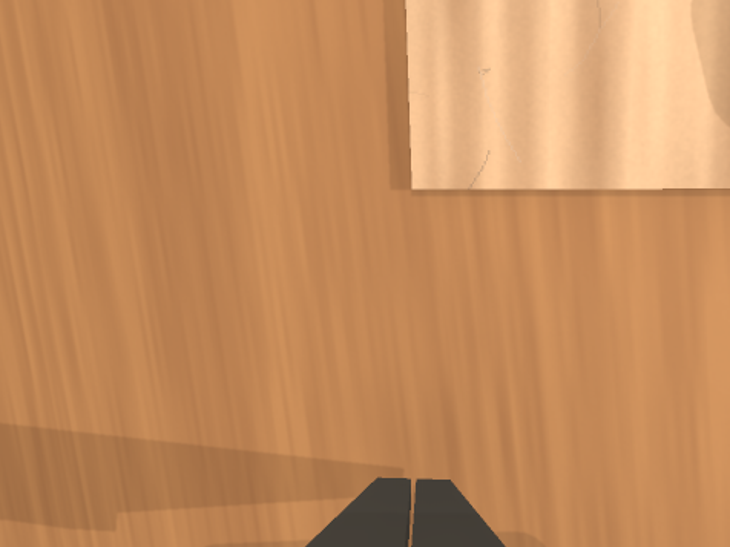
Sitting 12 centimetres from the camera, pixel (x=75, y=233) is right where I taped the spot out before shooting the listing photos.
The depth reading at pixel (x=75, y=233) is 12 centimetres.
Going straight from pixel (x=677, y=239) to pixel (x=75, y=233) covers 8.3 centimetres.
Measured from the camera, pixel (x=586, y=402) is 9.8 centimetres away.
